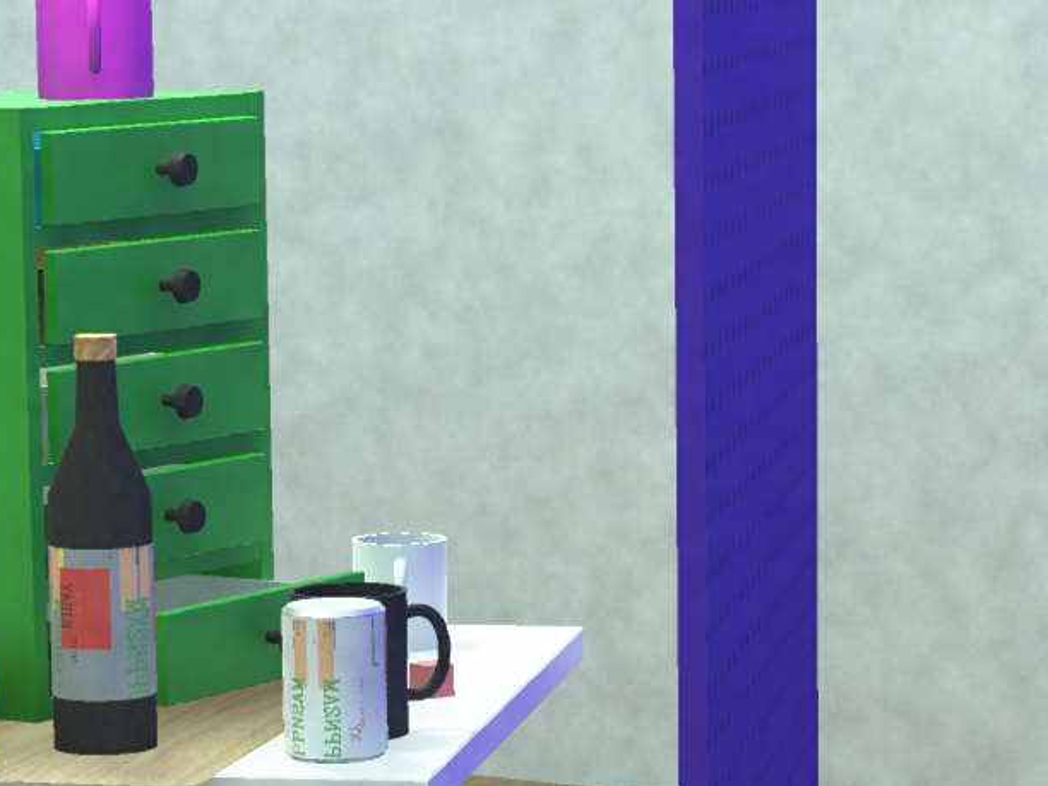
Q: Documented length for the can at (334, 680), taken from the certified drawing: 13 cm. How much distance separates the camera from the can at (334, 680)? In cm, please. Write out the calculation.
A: Actual size ≈ 13.0 cm (your figure)
Opposite edges: (333, 598), (336, 762)
Apparent size = √((336 − 333)² + (762 − 598)²) = 164 px
Focal length ≈ 4640 px
Distance from the camera = focal length × actual size / apparent size = 4640 × 13.0 / 164 = 367.8 cm
